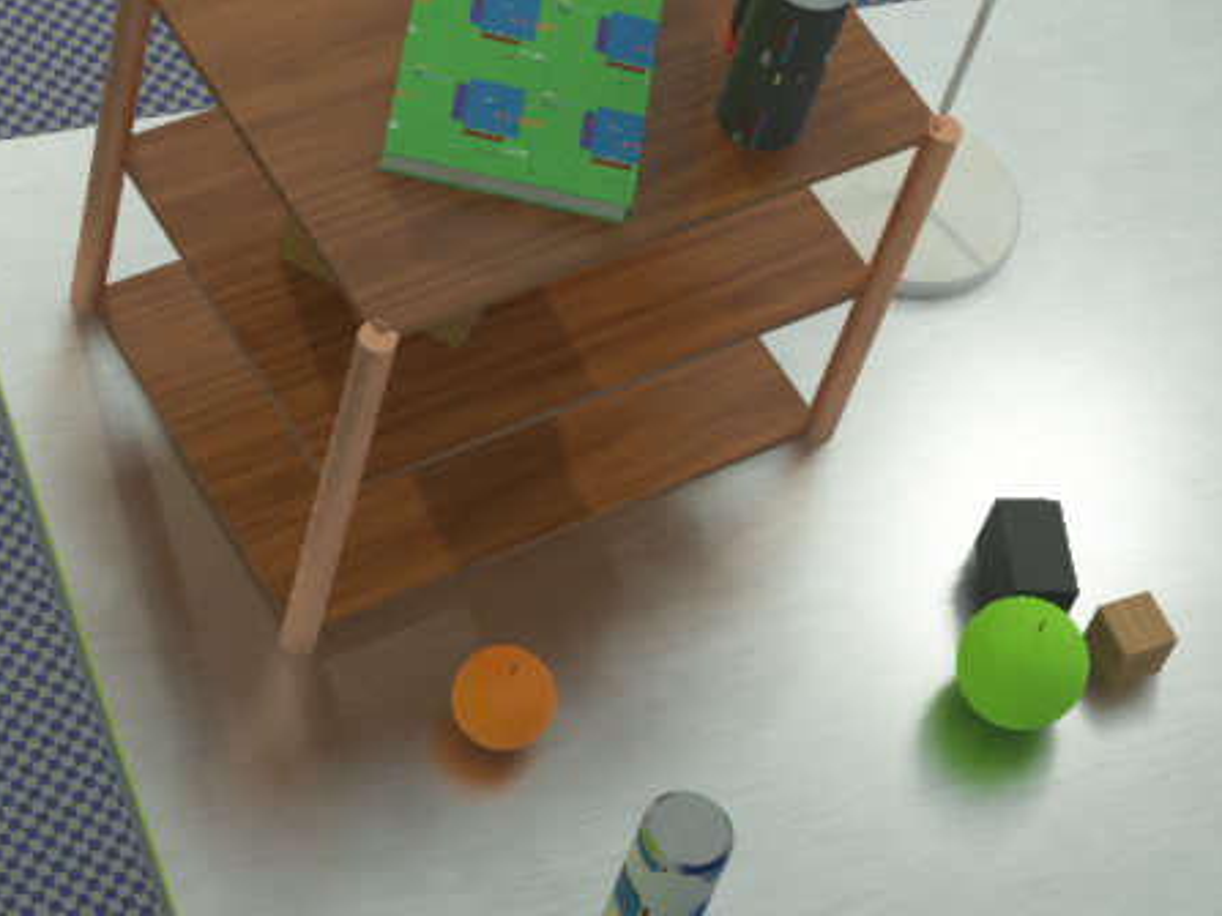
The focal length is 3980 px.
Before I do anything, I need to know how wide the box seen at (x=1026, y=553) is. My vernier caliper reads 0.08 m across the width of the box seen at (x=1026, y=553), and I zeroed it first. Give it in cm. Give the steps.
Physical span = 8.0 cm (your figure)
No estimate is needed, so the answer is 8.0 cm.
